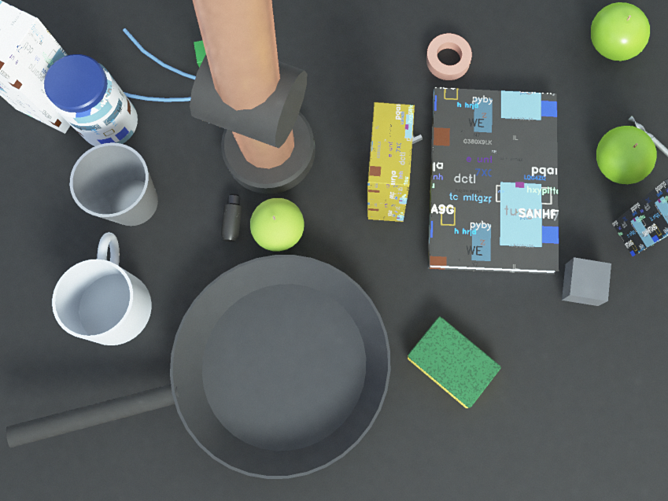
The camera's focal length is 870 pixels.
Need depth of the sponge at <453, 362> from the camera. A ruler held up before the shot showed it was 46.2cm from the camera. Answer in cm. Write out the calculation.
Depth = 46.2 cm (given)
So the depth is 46.2 cm.
